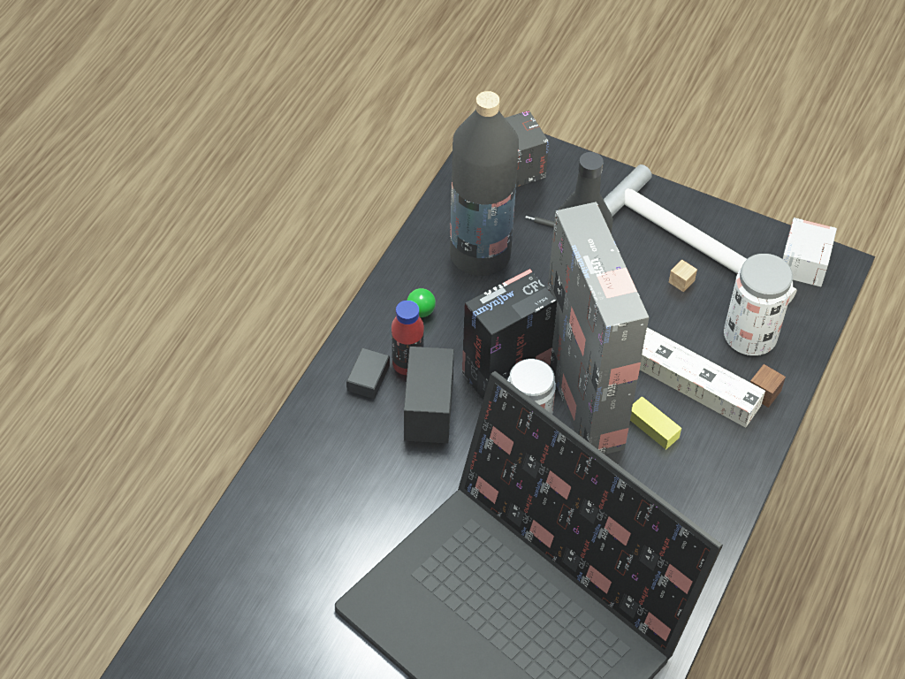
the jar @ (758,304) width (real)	0.07 m
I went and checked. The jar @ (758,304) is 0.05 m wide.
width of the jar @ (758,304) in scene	0.05 m
